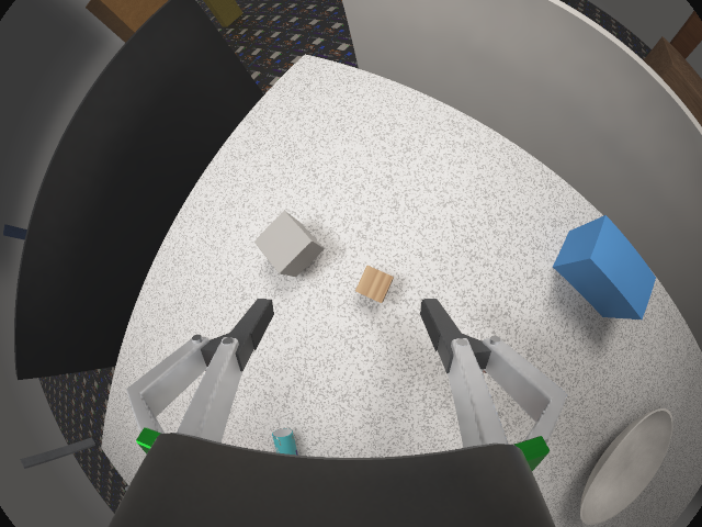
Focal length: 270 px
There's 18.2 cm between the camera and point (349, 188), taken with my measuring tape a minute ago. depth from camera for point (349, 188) 18.2 cm
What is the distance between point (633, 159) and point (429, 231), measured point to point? 23.2 cm
